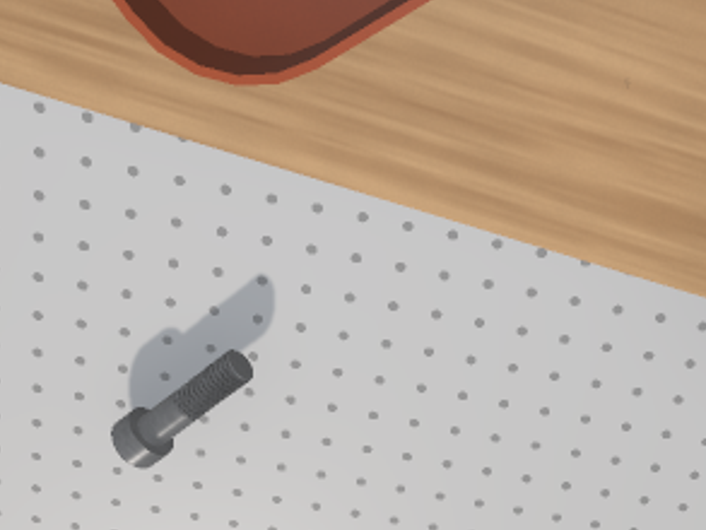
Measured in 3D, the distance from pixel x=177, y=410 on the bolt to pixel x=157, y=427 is 0.8 cm.
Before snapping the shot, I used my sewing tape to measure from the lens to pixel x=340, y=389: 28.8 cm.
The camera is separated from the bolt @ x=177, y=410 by 28.3 cm.
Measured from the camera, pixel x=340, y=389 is 28.8 cm away.
